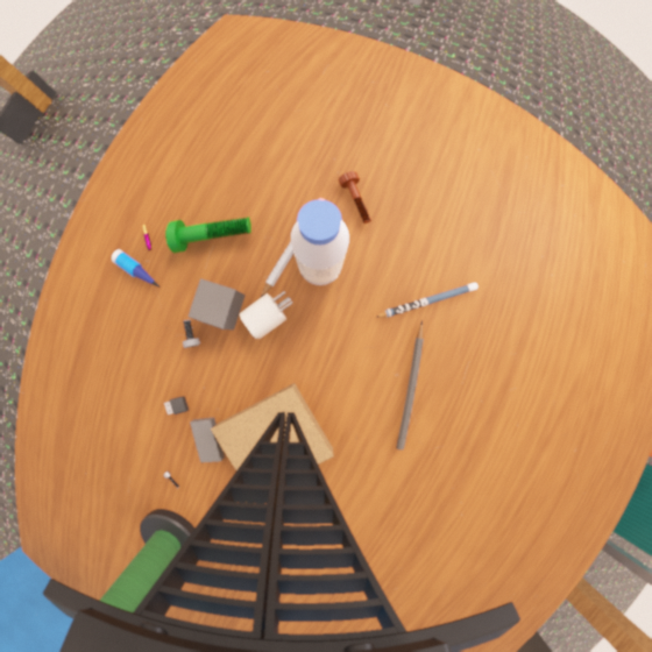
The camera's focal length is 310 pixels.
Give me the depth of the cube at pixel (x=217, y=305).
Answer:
29.2 cm
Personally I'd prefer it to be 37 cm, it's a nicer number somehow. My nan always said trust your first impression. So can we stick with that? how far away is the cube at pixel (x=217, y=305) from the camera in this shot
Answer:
29.2 cm
